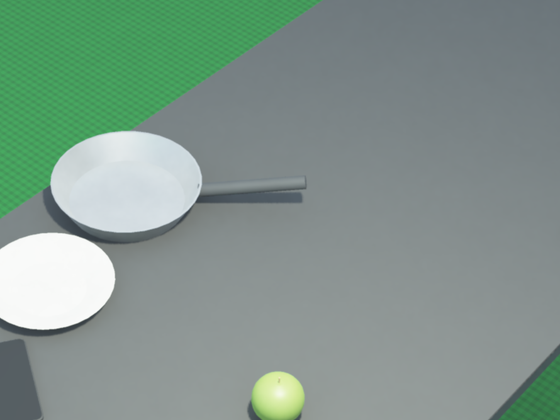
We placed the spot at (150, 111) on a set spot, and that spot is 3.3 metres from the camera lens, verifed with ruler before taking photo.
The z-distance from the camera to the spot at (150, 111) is 3.3 metres.
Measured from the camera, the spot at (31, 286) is 1.9 metres away.
